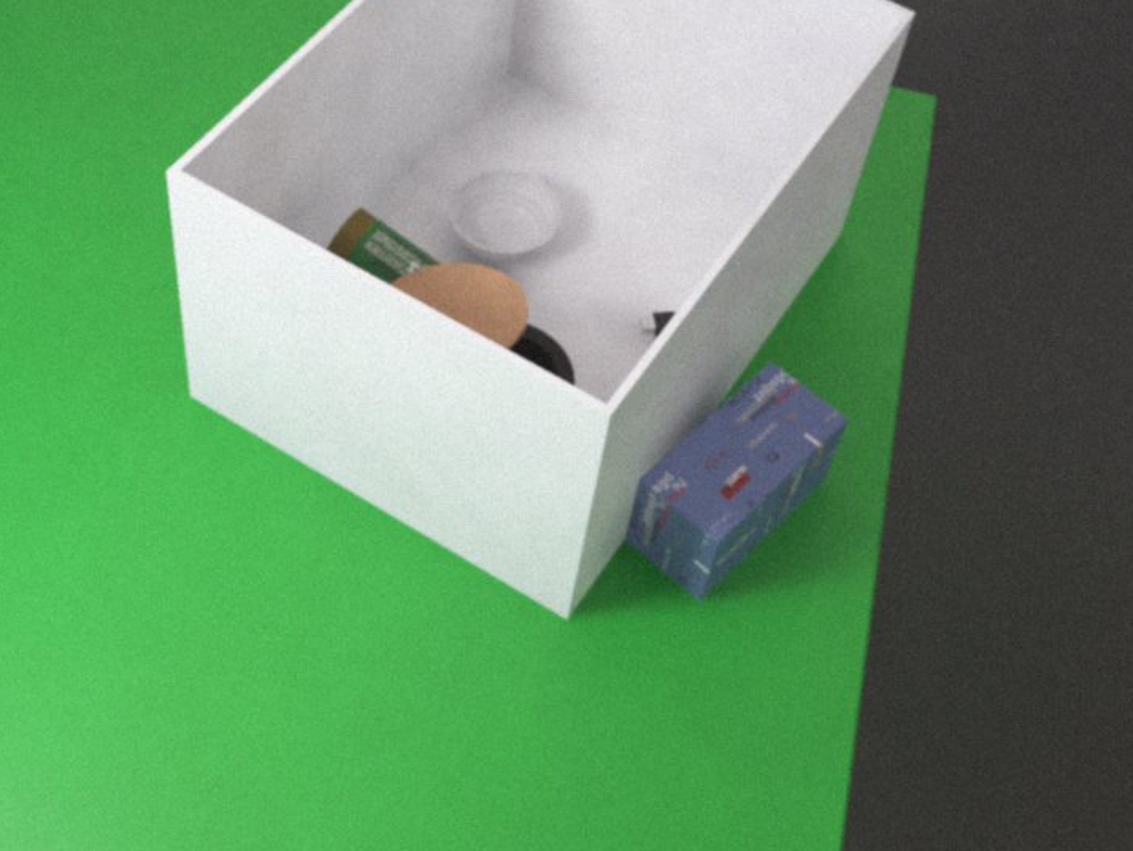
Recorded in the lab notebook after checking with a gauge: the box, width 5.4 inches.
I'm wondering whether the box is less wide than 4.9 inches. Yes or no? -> No
